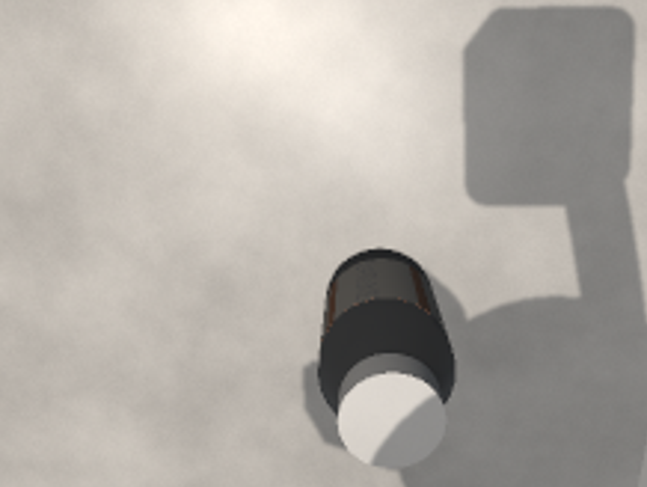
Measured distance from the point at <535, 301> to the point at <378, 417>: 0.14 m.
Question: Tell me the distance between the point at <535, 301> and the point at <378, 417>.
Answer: 0.14 m

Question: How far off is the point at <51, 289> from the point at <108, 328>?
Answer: 0.032 m

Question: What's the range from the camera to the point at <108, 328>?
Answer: 0.339 m

